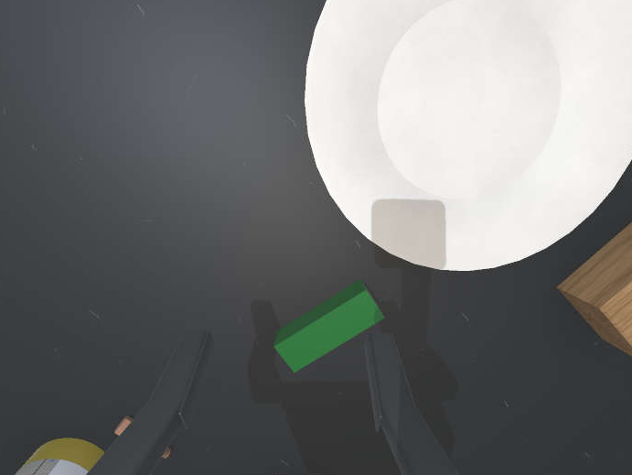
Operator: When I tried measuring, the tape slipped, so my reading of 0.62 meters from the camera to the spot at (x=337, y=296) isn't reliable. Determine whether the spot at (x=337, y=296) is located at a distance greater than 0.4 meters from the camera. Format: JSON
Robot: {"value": false}
